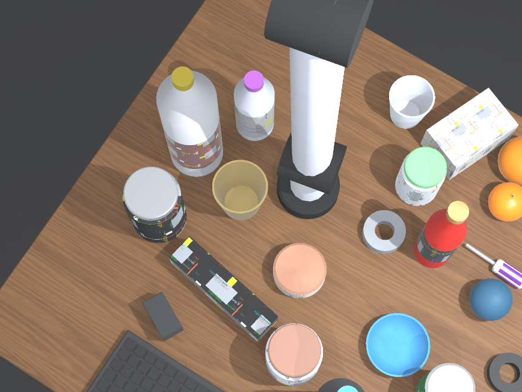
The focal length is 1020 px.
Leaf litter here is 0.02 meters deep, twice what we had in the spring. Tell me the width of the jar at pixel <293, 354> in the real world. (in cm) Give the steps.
Distance from the camera ≈ 152.1 cm
Edge pixels: (266, 354), (322, 354)
Apparent span = 322 - 266 = 56 px
Real span = distance from the camera × apparent span / focal length = 152.1 × 56 / 1020 = 8.4 cm
